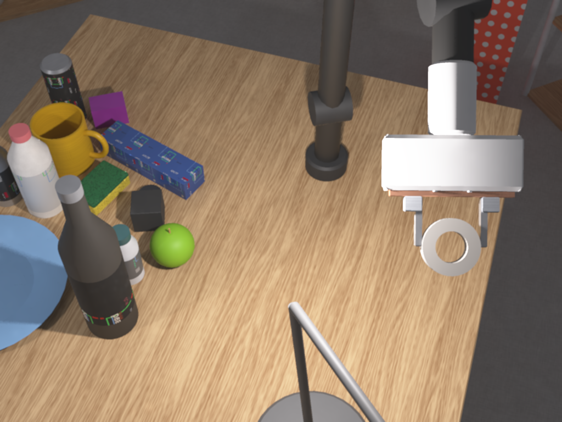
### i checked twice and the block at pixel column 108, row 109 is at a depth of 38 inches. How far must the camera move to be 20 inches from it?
18 inches.

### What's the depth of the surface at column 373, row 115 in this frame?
39.4 inches.

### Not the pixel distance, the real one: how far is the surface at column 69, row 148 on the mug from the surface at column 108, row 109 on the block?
3.6 inches.

